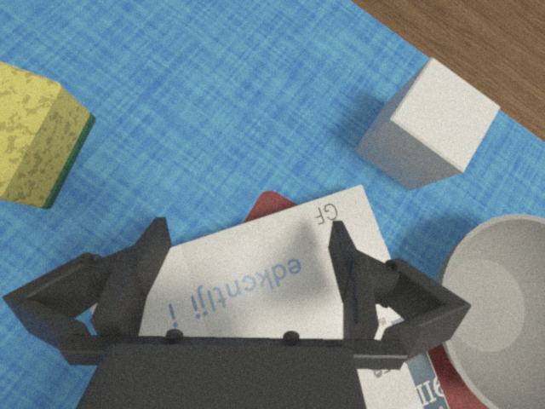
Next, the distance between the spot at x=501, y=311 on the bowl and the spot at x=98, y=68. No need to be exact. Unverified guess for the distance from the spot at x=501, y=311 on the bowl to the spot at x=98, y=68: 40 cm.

Close to 30 cm.

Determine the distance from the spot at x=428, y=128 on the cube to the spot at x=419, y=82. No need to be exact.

3 cm

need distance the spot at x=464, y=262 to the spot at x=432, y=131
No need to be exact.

It's about 9 cm.

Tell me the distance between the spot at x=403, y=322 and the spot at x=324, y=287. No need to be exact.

It's about 7 cm.

